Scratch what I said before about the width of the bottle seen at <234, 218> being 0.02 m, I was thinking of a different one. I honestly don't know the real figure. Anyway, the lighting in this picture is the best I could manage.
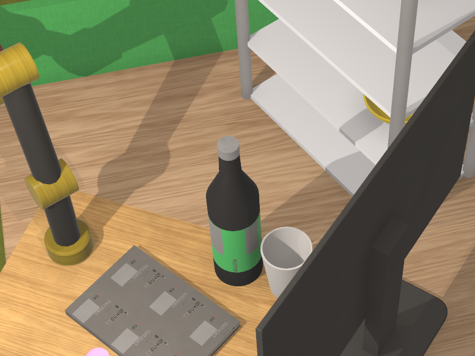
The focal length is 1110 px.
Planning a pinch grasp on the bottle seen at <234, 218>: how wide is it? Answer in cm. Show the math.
Depth ≈ 158.1 cm
Edge pixels: (208, 212), (259, 209)
Apparent span = √((259 - 208)² + (212 - 209)²) = 51 px
True span = depth × apparent span / focal length = 158.1 × 51 / 1110 = 7.3 cm
